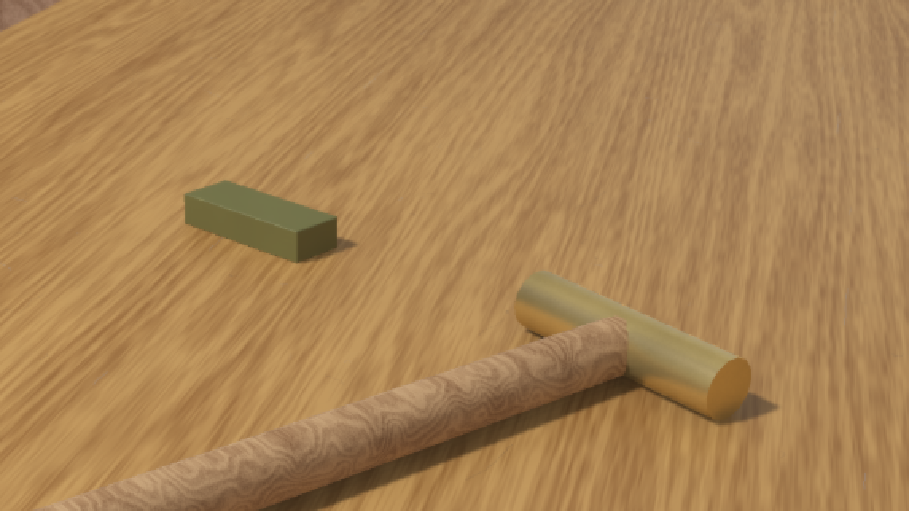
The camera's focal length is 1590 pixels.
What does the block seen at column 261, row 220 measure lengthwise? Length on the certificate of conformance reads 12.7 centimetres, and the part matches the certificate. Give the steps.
Real size = 12.7 cm (your figure)
Answer: 12.7 cm
